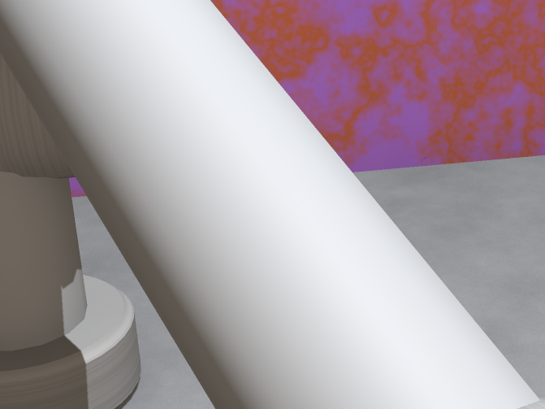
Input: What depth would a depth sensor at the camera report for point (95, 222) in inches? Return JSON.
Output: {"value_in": 25.3}
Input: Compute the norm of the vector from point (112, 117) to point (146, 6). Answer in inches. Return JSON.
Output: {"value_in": 1.2}
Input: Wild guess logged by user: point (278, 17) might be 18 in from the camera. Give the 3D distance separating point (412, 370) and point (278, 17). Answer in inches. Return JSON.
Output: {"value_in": 18.7}
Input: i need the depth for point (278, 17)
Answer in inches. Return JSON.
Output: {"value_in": 25.6}
